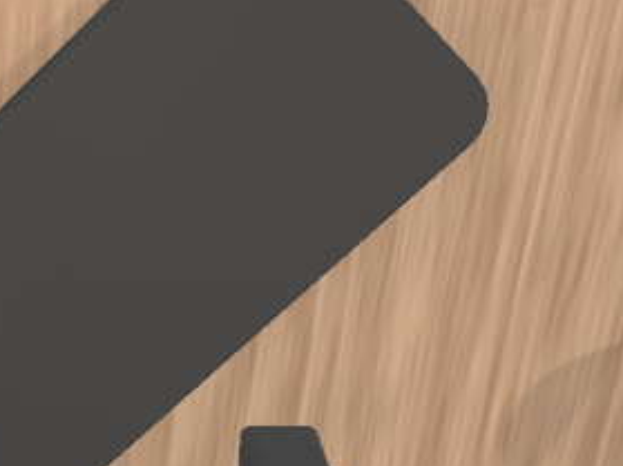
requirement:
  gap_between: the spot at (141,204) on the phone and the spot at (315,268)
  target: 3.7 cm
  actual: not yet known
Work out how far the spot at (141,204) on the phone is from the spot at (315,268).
around 4 cm
